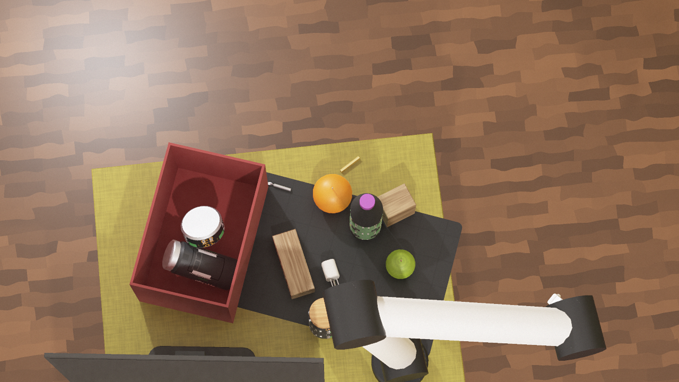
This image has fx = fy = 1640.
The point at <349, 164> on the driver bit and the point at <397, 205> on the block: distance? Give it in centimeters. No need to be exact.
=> Going straight from the point at <349, 164> on the driver bit to the point at <397, 205> on the block covers 16 cm.
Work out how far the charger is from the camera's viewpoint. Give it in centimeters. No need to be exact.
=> The depth of the charger is 336 cm.
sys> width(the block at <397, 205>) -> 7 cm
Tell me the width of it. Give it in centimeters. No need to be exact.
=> Measured across, the block at <397, 205> comes to 7 cm.
